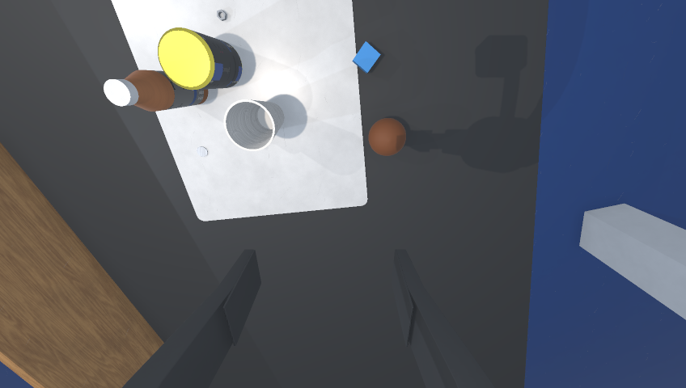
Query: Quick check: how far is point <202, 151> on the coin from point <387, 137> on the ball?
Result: Approx. 35.7cm.
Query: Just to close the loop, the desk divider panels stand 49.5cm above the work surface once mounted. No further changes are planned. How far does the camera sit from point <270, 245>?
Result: Approx. 58.8cm.
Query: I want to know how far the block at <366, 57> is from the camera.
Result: Approx. 40.3cm.
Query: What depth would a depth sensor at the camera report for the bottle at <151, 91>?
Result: Approx. 32.7cm.
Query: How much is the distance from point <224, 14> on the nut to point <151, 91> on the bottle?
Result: Approx. 17.7cm.
